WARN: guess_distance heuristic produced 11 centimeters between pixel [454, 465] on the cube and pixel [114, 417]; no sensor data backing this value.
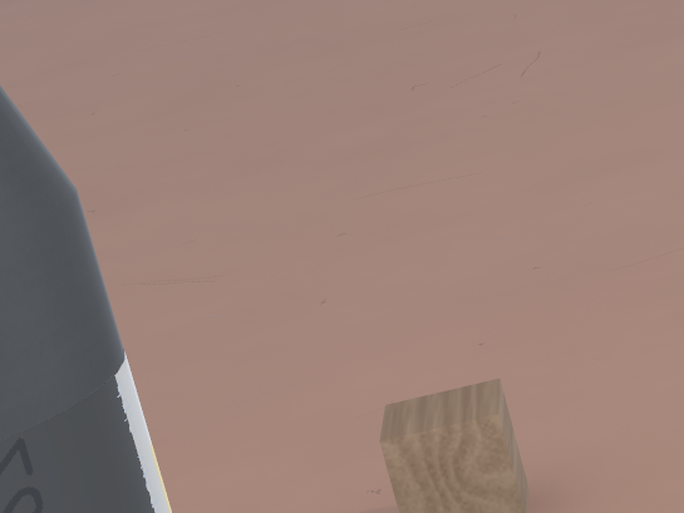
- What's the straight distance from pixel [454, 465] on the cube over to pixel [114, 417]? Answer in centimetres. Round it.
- Close to 26 centimeters.
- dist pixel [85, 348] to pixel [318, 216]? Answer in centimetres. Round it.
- About 58 centimeters, straight-line.
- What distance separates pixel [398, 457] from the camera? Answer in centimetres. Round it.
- Close to 69 centimeters.
